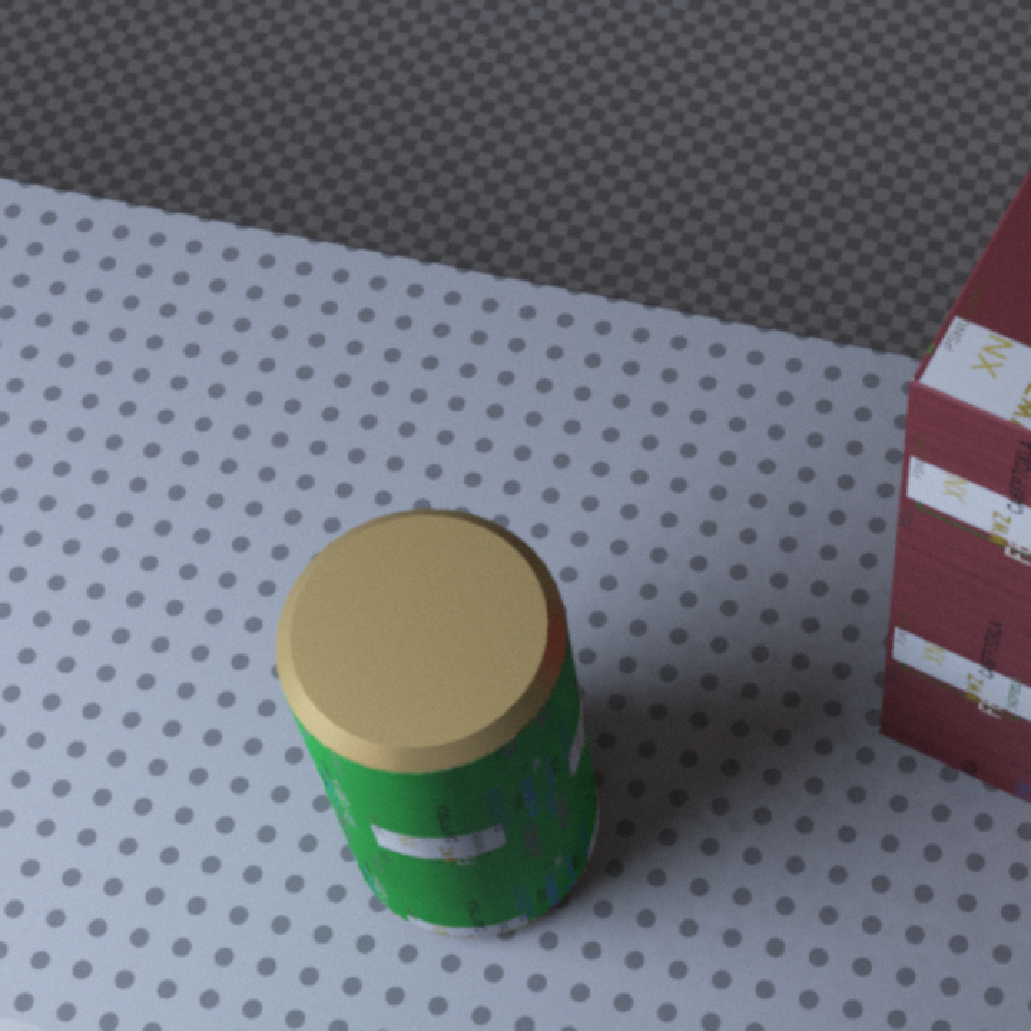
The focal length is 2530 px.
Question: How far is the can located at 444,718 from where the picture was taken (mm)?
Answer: About 560 millimeters from the camera.

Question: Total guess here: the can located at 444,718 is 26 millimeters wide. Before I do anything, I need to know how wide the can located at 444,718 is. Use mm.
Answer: Roughly 64 millimeters.

